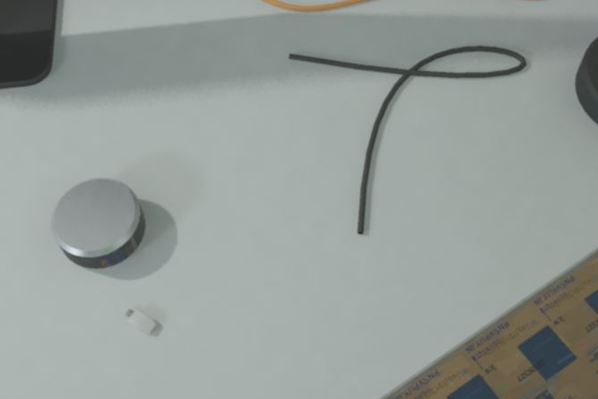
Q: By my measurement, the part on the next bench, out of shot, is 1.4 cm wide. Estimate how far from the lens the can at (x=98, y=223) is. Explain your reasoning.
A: Physical span ≈ 8.3 cm
Edges: (56, 241), (140, 206)
Apparent span = √((140 − 56)² + (241 − 206)²) = 91 px
Focal length ≈ 780 px
Distance = focal length × physical span ÷ apparent span = 780 × 8.3 ÷ 91 = 71.1 cm
